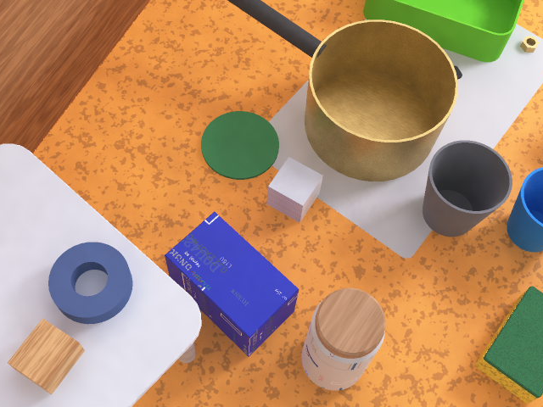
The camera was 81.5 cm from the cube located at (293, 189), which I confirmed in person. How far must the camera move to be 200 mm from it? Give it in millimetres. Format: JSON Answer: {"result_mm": 615}
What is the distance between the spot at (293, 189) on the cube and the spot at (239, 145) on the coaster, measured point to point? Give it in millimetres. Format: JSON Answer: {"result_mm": 110}
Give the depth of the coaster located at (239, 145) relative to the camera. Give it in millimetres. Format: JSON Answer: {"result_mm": 885}
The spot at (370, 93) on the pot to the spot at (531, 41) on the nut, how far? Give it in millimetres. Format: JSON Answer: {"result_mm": 240}
